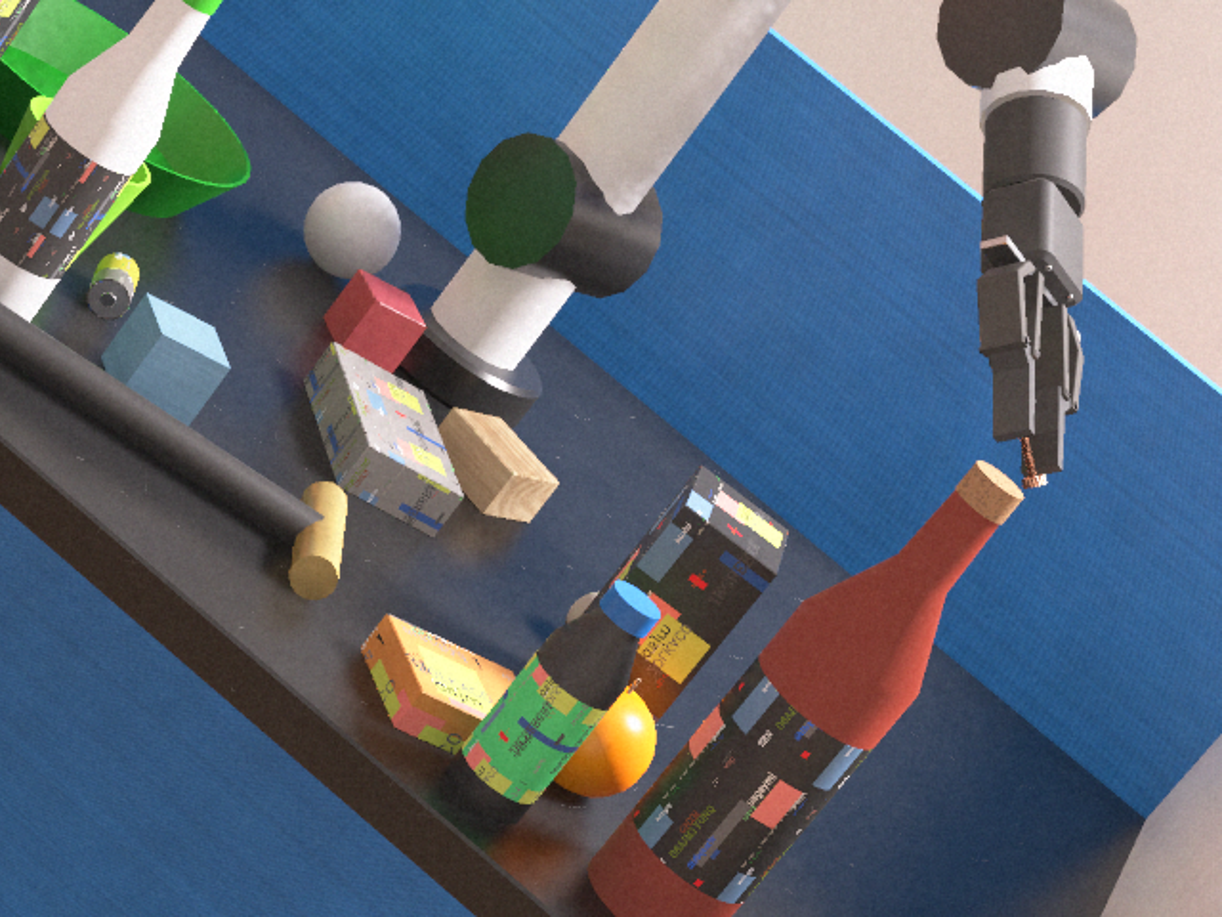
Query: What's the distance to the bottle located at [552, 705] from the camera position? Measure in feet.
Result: 5.9ft
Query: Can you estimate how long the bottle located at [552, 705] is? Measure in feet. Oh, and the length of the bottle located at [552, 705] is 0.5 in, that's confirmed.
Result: Roughly 0.5ft. The 0.5 in figure must have the wrong number or unit.
